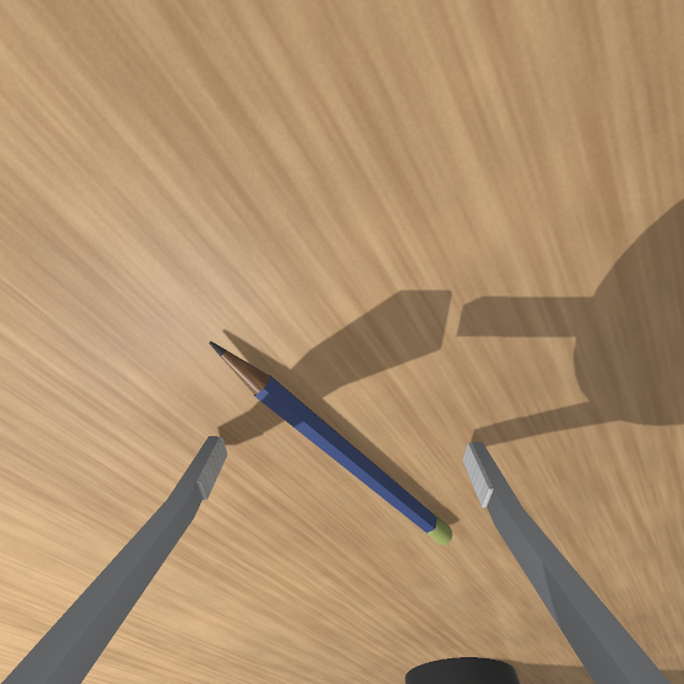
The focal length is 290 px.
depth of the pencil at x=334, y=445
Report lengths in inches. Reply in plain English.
It's roughly 4 inches from the lens.
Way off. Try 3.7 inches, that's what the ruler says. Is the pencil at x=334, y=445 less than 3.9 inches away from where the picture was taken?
Yes
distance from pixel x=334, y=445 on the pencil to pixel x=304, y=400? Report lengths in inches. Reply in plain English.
It comes to 0.7 inches.
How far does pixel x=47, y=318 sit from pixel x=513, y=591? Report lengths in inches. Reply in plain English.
I get 9.3 inches.
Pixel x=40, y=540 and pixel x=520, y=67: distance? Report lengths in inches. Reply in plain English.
I get 9.5 inches.
